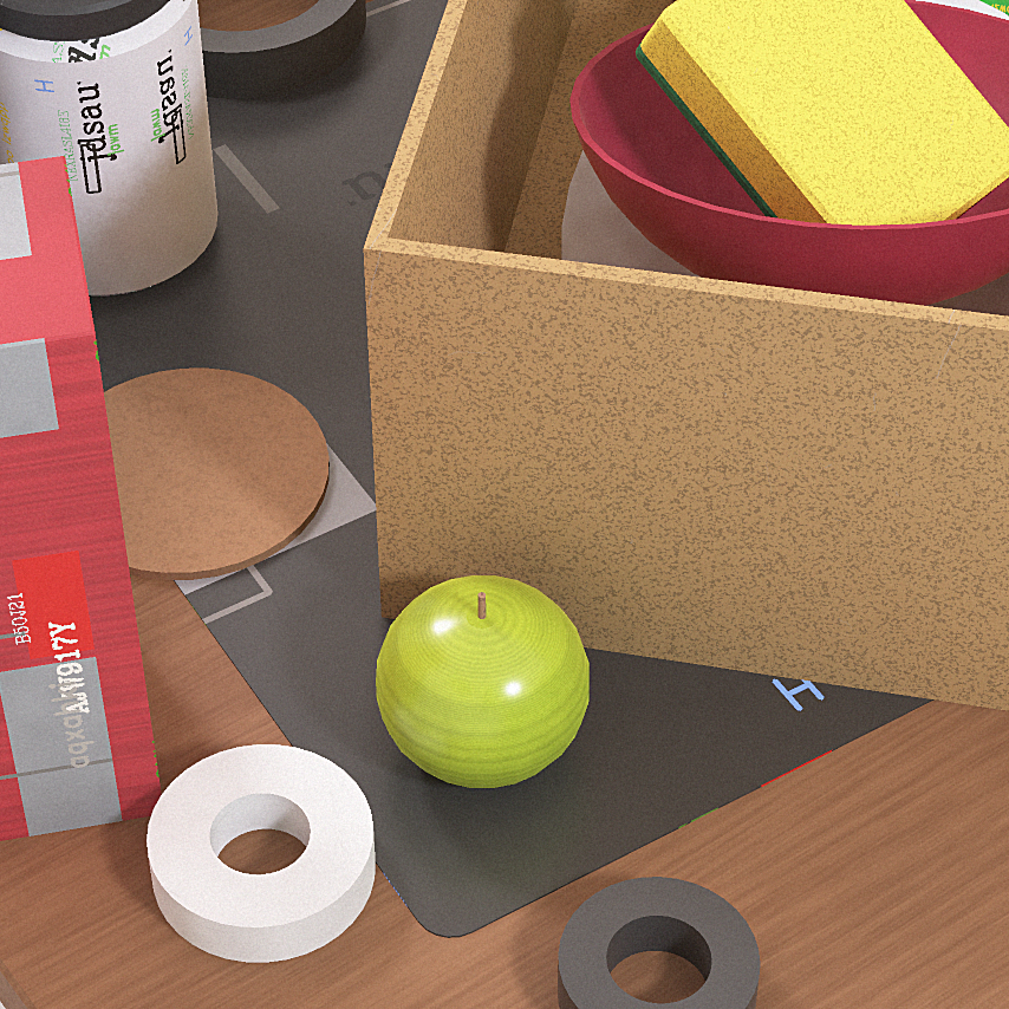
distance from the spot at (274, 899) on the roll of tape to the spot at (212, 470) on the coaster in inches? Around 8 inches.
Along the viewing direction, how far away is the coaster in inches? Around 40.8 inches.
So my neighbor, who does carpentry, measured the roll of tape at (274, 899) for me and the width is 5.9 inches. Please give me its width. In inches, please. 5.9 inches.
